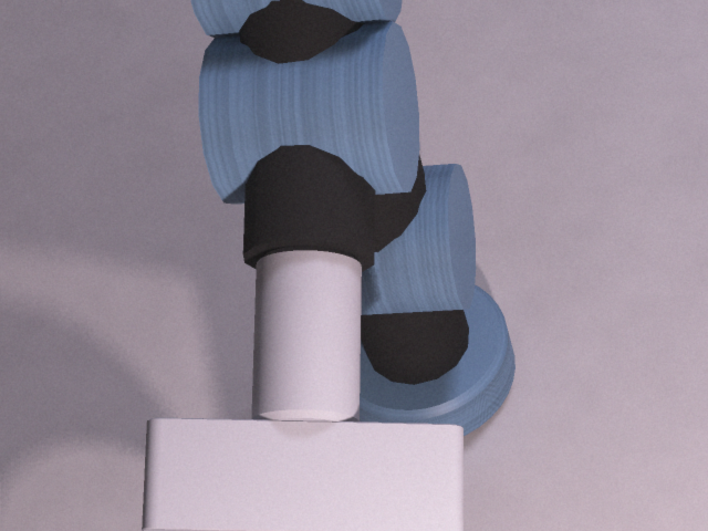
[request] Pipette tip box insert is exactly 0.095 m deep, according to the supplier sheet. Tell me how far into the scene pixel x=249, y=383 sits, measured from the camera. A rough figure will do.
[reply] 1.14 m
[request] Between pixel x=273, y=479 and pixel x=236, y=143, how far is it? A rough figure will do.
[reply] 0.15 m
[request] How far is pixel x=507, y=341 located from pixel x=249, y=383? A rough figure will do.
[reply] 0.16 m
